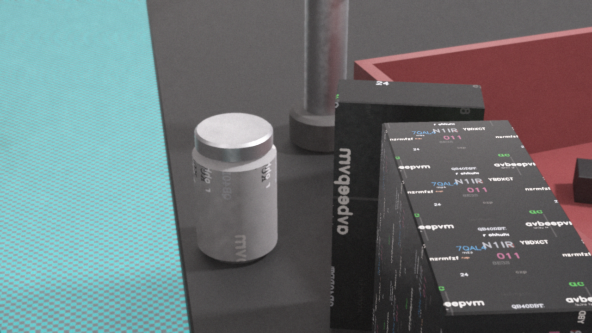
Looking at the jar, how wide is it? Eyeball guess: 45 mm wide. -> 63 mm wide.
